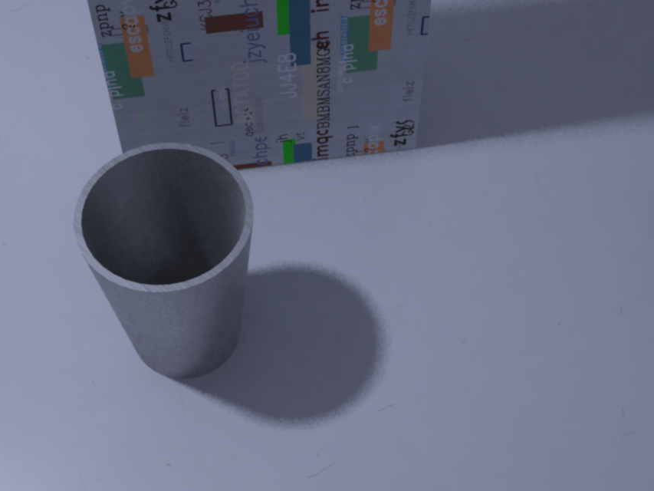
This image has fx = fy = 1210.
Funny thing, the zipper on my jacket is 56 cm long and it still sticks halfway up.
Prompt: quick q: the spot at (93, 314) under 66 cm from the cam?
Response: Yes

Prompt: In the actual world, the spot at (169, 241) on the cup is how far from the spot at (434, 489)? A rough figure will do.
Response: 16 cm

